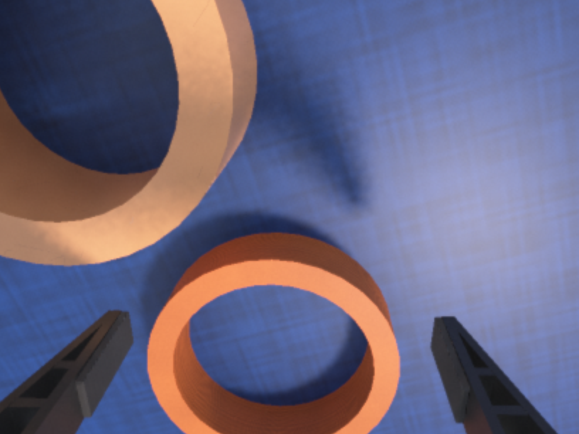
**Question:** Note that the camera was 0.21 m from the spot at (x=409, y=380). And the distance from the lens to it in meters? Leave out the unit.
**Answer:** 0.21

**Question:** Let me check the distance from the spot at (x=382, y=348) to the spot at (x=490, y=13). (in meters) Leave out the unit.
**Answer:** 0.121

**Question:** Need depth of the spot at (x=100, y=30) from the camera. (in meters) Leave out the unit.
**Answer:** 0.167

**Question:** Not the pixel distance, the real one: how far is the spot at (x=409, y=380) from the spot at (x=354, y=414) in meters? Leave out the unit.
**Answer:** 0.035

